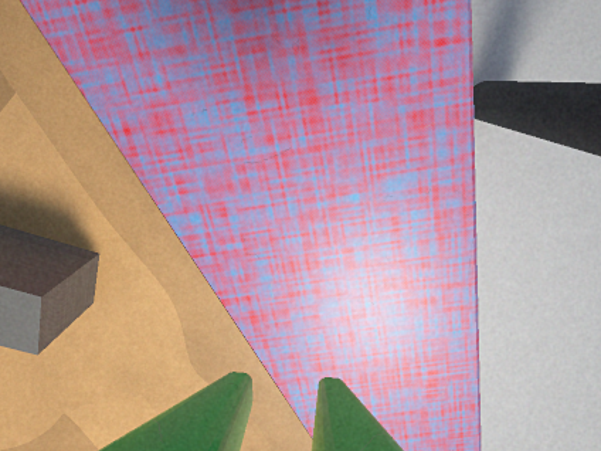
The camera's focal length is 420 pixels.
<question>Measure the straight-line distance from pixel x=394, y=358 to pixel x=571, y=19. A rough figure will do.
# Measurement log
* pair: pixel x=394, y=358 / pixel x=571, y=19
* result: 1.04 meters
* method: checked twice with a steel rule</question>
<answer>1.04 meters, going by the figure you gave.</answer>
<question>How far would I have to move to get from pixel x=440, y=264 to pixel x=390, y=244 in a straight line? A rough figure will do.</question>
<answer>0.03 meters</answer>
